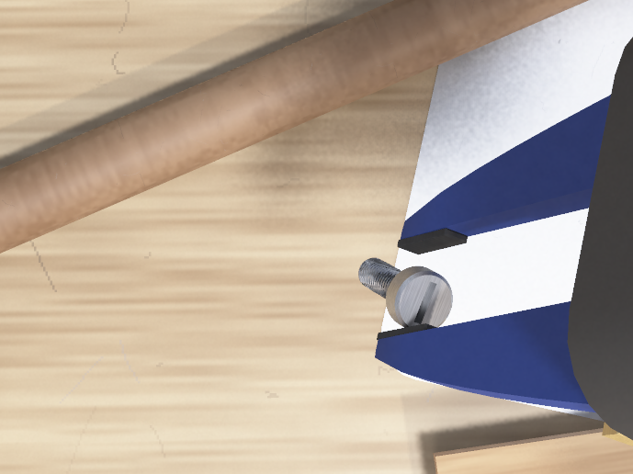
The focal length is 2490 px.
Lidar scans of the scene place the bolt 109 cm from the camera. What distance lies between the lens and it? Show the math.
Depth = 109.0 cm (given)
There's nothing to calculate: the depth is 109.0 cm.
